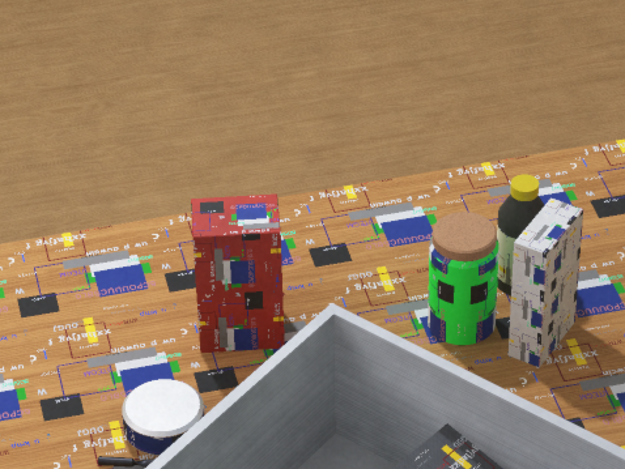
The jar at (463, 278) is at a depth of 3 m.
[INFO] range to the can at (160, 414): 2.9 m.
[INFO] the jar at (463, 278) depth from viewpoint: 3 m.
